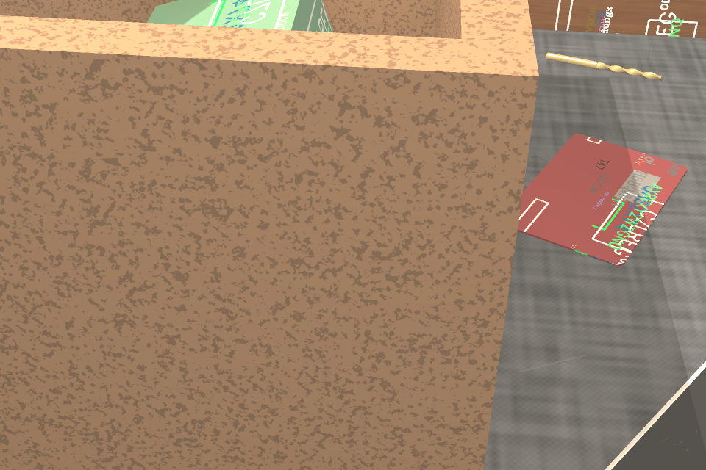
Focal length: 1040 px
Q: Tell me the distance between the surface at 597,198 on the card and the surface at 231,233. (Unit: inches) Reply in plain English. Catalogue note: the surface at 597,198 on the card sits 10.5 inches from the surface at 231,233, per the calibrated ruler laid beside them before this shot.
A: Straight-line distance, the surface at 597,198 on the card to the surface at 231,233: 10.5 inches.
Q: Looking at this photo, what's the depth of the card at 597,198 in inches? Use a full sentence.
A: The depth of the card at 597,198 is 16.5 inches.
